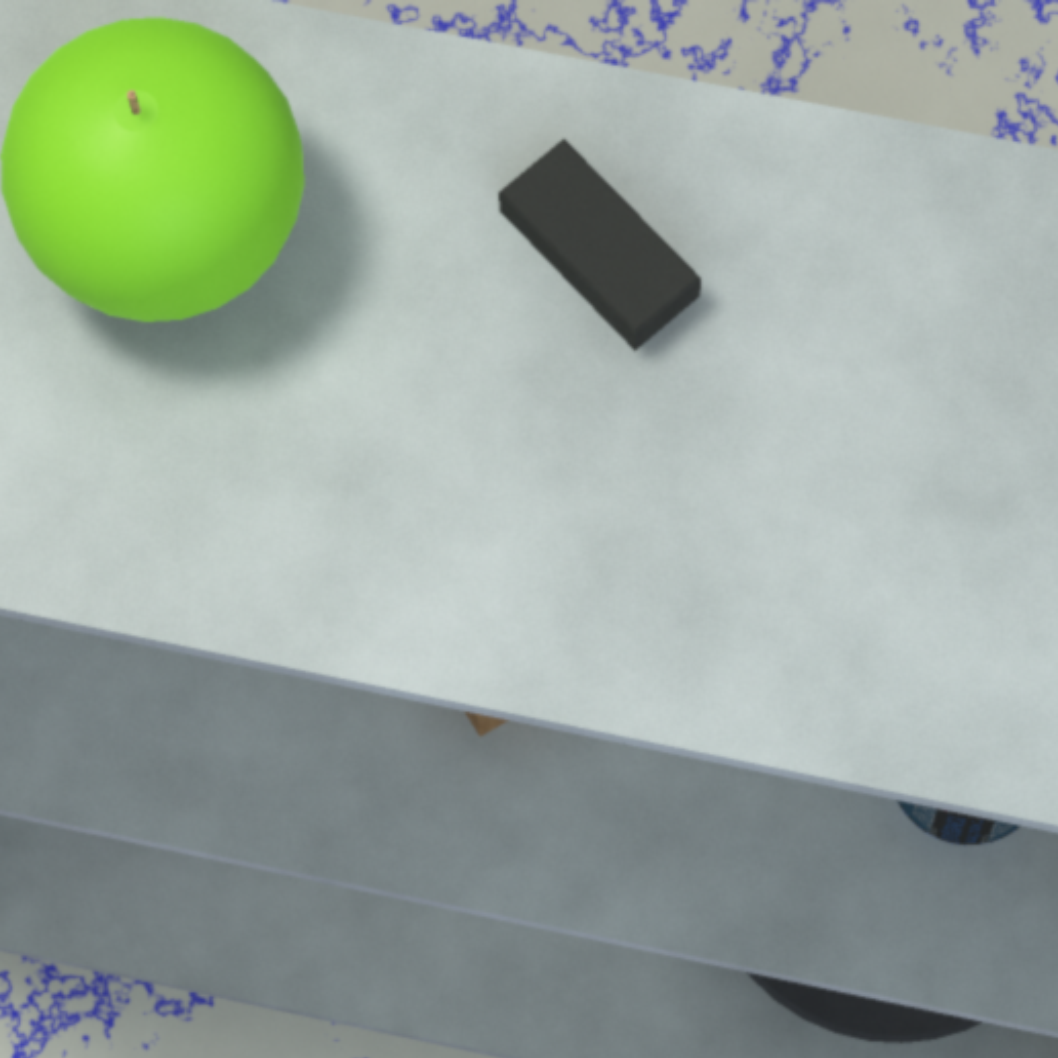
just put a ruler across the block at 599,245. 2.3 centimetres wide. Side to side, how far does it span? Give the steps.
Real size = 2.3 cm, as given
No estimate is needed, so the answer is 2.3 cm.
